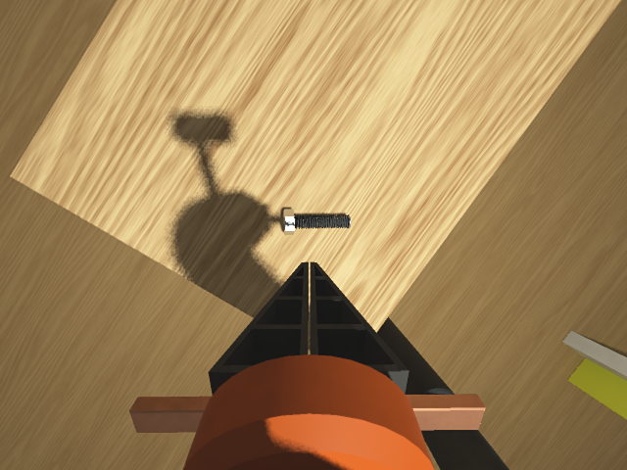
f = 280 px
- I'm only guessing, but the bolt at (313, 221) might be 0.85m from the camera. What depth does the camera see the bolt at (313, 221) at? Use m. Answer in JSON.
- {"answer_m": 0.384}
